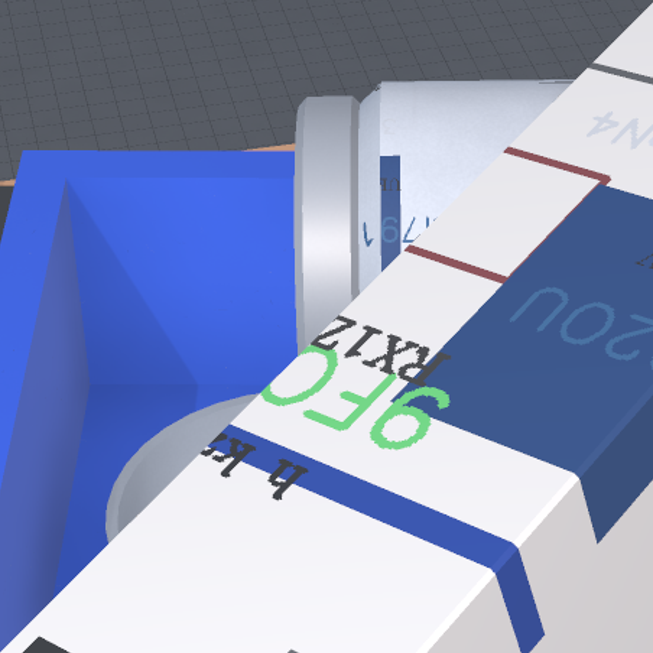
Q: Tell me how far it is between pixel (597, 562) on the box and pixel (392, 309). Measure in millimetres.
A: 56
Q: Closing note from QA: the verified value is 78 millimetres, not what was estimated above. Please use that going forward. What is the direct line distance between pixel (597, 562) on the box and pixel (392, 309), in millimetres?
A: 78
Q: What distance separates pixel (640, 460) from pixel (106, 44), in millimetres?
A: 2928
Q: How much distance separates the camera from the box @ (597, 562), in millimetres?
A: 465
